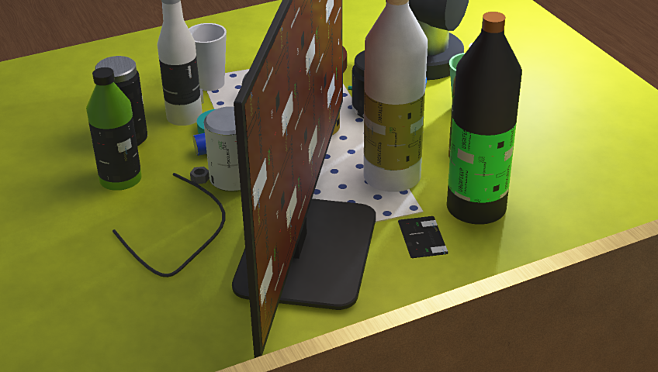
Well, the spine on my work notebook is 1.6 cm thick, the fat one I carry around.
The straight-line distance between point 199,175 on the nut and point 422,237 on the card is 35.7 cm.
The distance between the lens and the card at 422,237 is 145.9 cm.
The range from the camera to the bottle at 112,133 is 149.7 cm.
